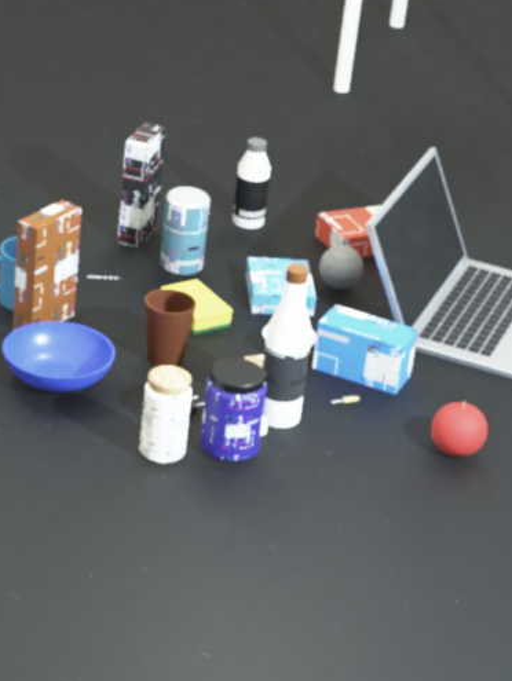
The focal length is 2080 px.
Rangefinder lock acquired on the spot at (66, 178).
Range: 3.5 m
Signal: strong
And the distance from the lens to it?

3.5 m

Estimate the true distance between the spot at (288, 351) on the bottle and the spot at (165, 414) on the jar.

~0.21 m

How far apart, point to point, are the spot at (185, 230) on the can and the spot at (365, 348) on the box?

~0.39 m

